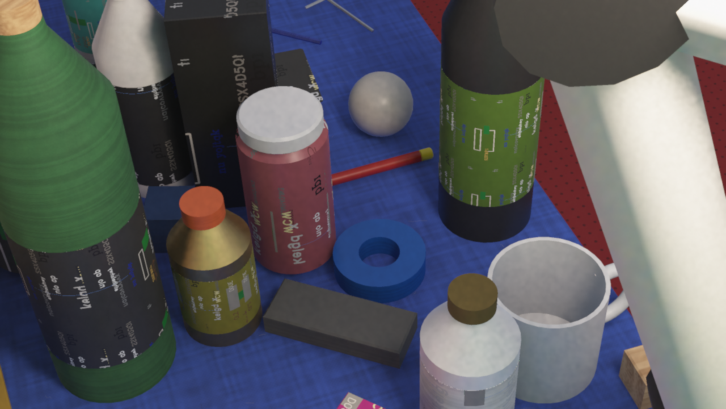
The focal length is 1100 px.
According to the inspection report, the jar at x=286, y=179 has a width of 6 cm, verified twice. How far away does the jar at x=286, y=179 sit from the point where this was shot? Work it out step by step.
Real size = 6.0 cm (as stated)
Edge pixels: (242, 185), (330, 174)
Size in pixels = √((330 - 242)² + (185 - 174)²) = 89 px
Depth = focal length · real size / size in pixels = 1100 · 6.0 / 89 = 74.2 cm
